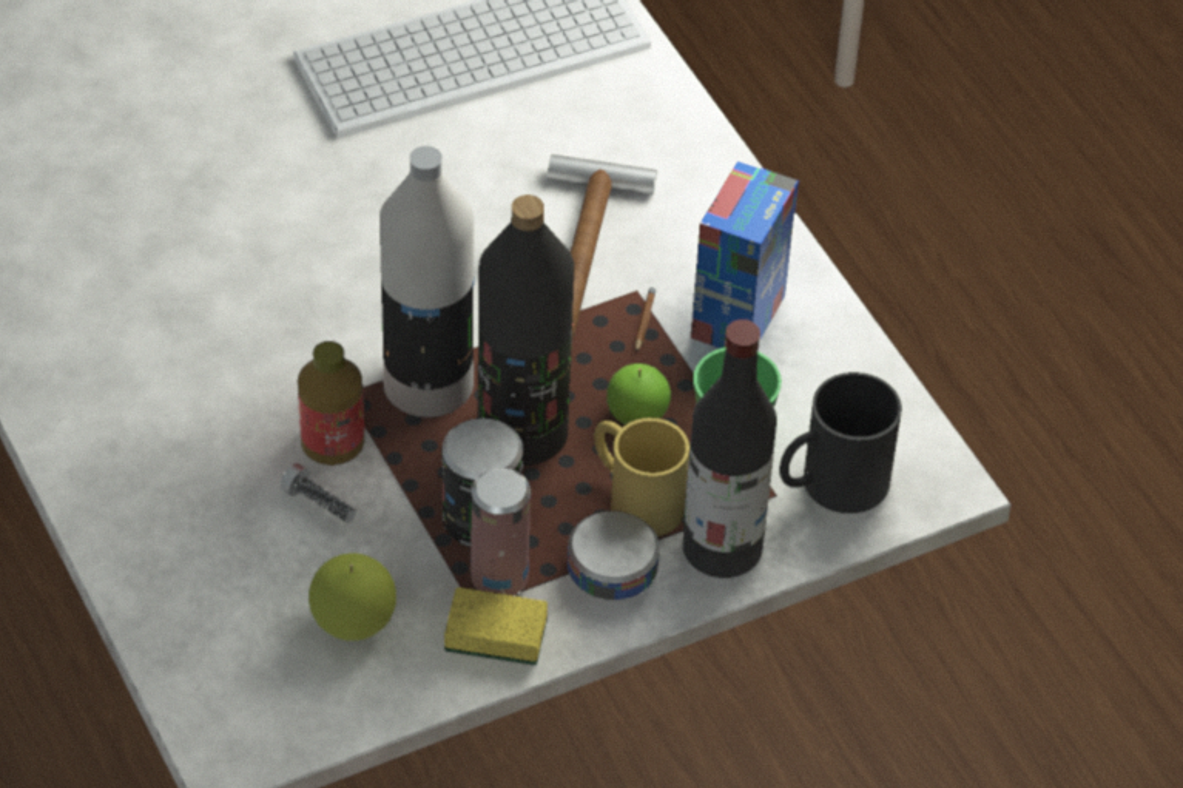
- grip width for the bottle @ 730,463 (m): 0.07
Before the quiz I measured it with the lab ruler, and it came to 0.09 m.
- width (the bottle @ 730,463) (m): 0.09
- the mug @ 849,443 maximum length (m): 0.16
